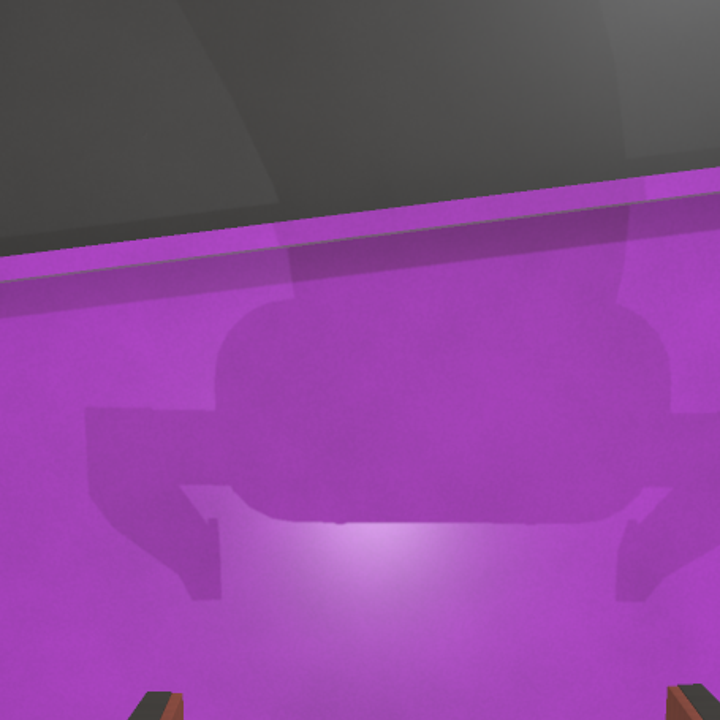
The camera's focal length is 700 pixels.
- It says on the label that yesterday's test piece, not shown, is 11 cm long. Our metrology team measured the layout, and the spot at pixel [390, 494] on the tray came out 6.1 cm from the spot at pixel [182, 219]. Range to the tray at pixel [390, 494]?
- 12.6 cm
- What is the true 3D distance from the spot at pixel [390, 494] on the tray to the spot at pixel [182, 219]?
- 6.1 cm
